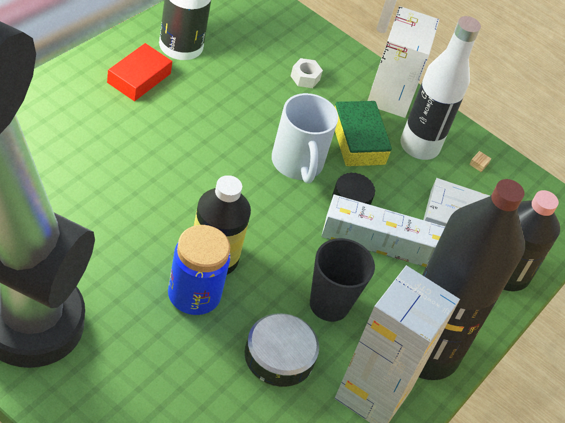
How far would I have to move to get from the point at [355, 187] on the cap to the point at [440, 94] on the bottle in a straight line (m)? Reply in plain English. I get 0.17 m.
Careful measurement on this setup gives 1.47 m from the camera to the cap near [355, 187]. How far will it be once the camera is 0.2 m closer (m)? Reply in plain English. Going by the figure you gave, it's 1.27 m.
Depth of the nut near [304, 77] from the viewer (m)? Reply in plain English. 1.6 m.
